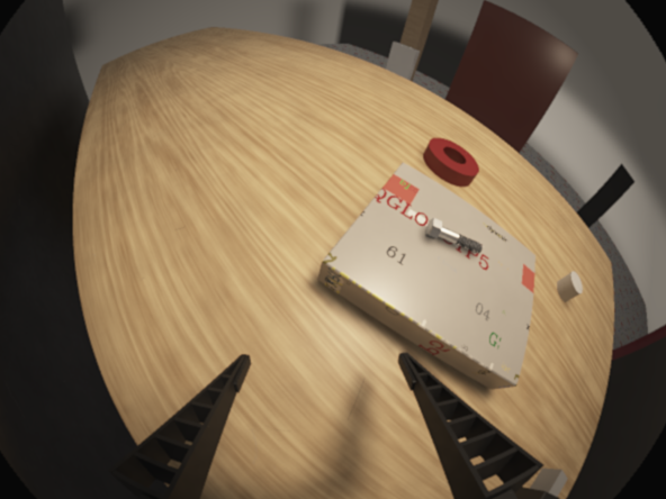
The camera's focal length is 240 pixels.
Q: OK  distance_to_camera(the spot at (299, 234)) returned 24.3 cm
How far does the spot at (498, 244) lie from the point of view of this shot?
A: 23.1 cm.
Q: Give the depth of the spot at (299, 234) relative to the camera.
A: 24.3 cm.
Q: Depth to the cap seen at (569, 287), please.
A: 23.7 cm.
